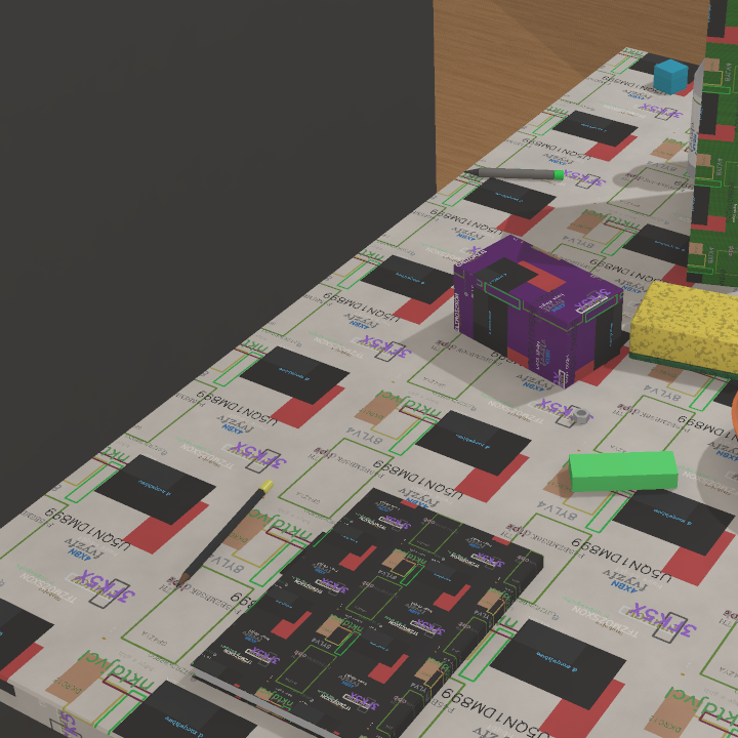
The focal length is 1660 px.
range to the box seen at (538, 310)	1.43 m
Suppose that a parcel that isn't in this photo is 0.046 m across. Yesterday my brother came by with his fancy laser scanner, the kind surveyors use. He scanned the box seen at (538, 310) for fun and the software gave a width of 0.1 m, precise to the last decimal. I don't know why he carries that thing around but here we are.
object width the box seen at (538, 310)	0.1 m
